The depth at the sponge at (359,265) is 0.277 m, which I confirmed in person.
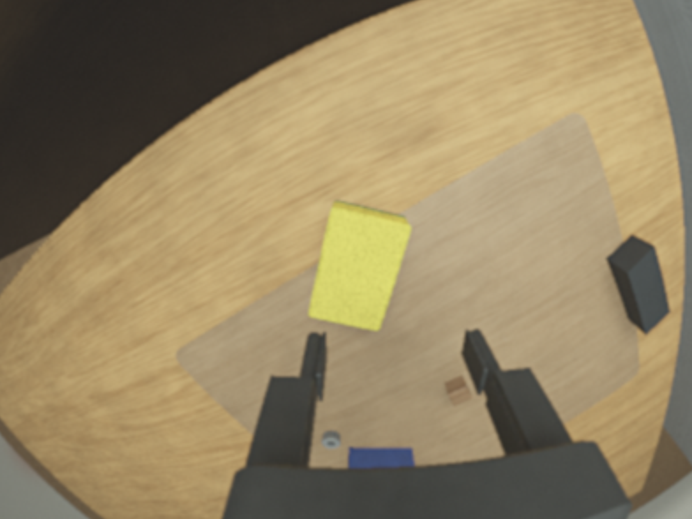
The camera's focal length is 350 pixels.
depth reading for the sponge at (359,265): 0.277 m
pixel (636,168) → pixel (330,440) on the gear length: 0.459 m
